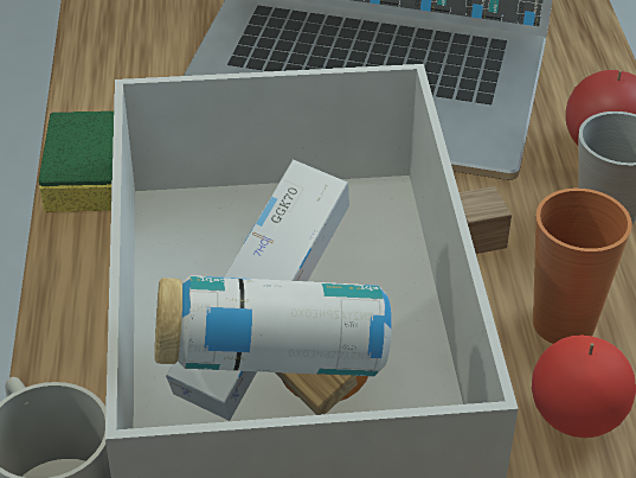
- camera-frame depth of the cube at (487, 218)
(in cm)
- Approx. 108.9cm
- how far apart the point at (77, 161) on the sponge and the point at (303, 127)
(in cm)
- Approx. 19.9cm
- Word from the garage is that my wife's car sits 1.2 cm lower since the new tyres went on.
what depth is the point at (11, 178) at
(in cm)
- Approx. 251.6cm
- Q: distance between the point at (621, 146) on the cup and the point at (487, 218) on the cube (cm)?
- Approx. 14.8cm
